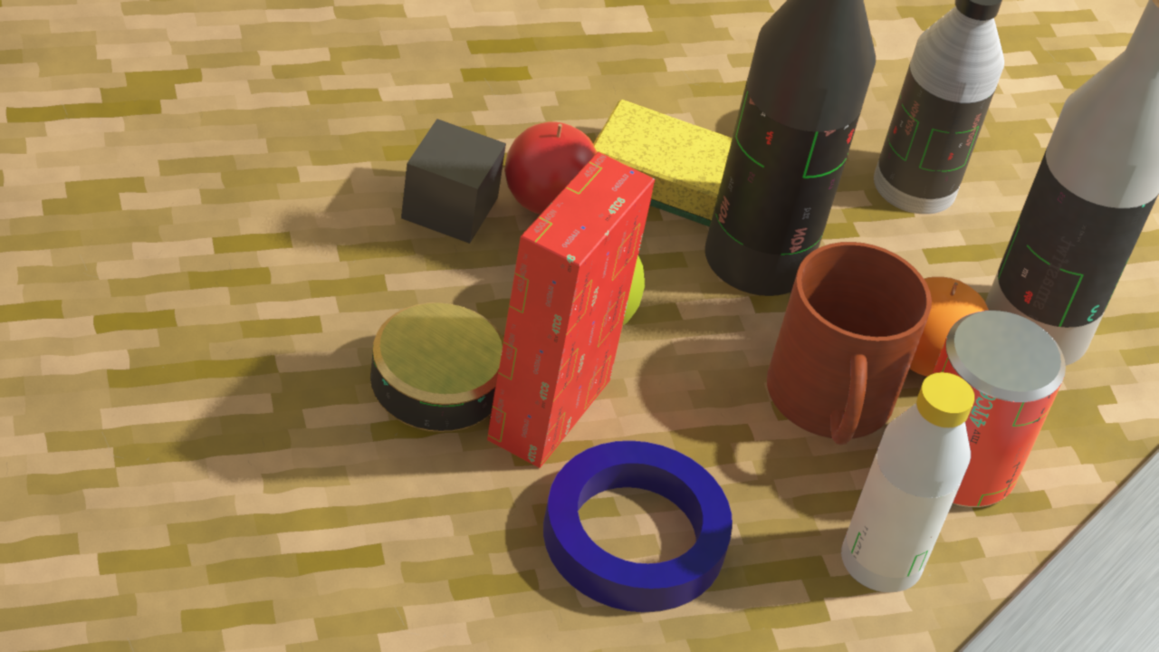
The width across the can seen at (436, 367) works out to 0.08m.
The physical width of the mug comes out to 0.08m.
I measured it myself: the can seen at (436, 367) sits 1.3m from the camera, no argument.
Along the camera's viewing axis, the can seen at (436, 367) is 1.3m out.
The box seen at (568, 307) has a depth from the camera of 1.2m.
